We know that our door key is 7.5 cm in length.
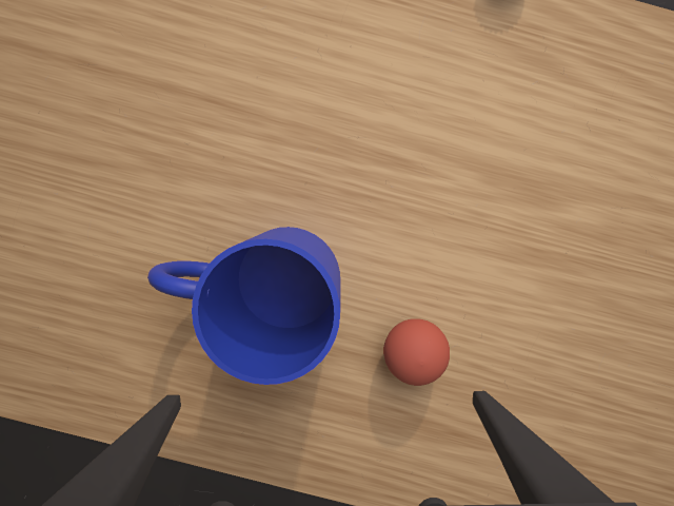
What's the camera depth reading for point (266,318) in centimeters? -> ~32 cm
